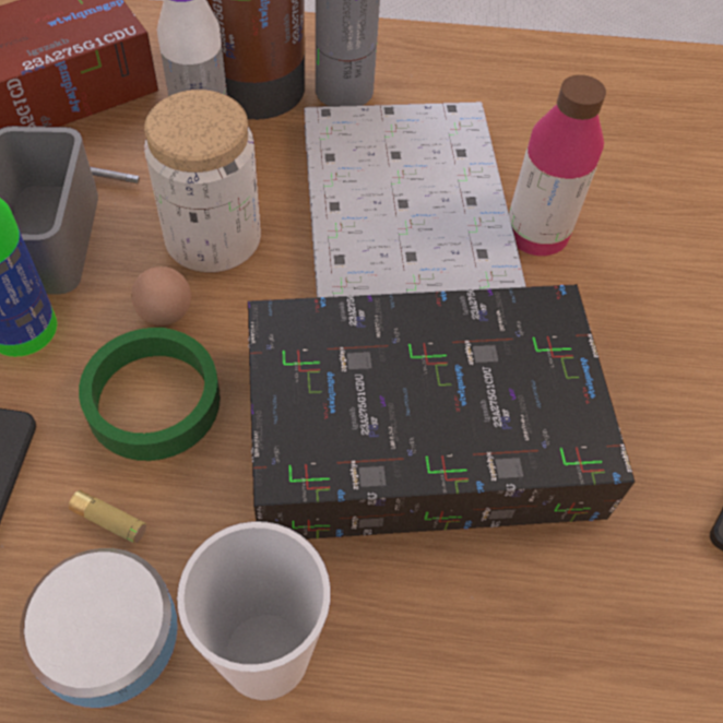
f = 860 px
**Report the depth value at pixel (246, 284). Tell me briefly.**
Pixel (246, 284) sits 65.5 centimetres from the camera.

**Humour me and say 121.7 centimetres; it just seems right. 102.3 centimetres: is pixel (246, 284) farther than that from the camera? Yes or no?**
No

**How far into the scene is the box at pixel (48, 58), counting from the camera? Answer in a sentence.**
The camera is separated from the box at pixel (48, 58) by 69.5 centimetres.

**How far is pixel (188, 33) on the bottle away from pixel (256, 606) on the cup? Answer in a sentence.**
In the real scene, pixel (188, 33) on the bottle and pixel (256, 606) on the cup are separated by 42 centimetres, point to point.

